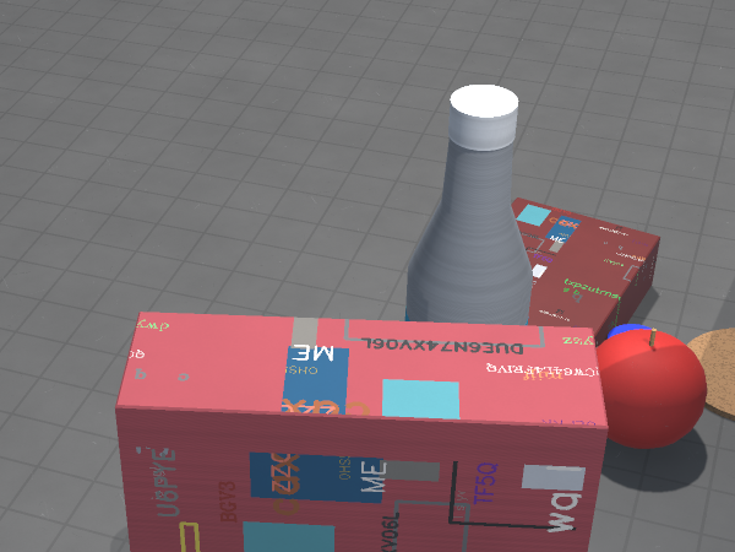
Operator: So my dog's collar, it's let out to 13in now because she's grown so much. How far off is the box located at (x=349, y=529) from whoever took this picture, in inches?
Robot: 21.2in.
